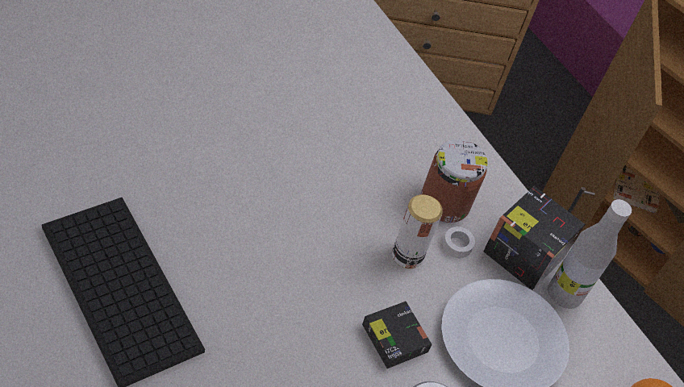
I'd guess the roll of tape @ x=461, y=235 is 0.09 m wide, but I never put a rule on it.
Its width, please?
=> Approx. 0.05 m.
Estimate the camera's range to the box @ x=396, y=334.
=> Approx. 1.35 m.
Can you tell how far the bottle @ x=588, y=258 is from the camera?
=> Approx. 1.36 m.
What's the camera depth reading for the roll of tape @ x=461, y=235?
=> Approx. 1.51 m.
